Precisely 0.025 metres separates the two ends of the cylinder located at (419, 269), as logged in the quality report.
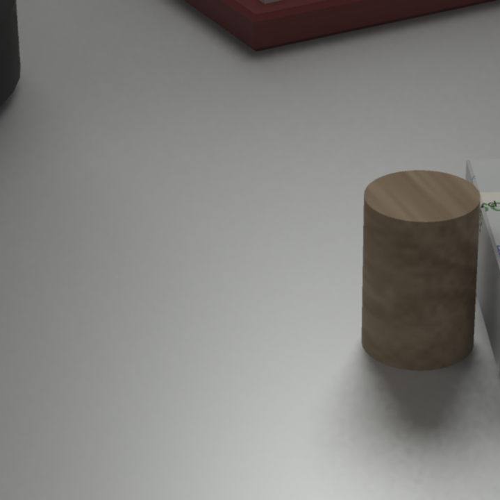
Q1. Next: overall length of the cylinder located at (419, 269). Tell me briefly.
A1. Along its longest axis, the cylinder located at (419, 269) measures 0.025 metres.

